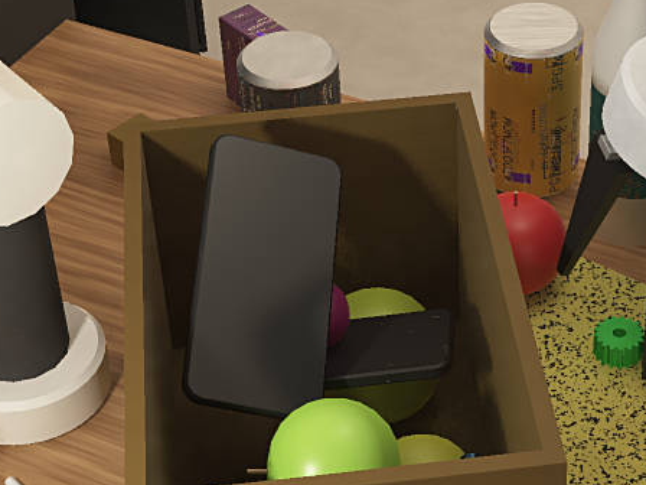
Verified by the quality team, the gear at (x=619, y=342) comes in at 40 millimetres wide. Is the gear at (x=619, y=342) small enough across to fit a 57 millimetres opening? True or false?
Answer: true
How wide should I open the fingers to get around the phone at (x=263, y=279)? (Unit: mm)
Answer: 98 millimetres
